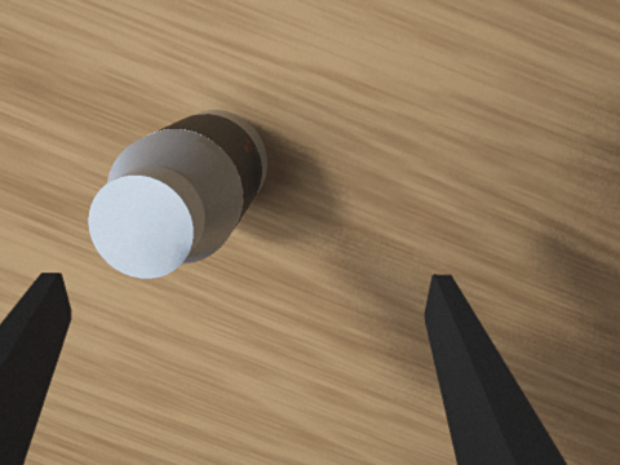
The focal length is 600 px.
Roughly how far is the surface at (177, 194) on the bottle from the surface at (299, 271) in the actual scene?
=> 11.3 cm.
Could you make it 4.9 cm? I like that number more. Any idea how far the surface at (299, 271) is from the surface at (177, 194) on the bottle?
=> 11.3 cm.
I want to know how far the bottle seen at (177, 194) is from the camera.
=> 16 cm.
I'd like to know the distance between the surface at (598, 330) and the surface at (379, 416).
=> 10.5 cm.
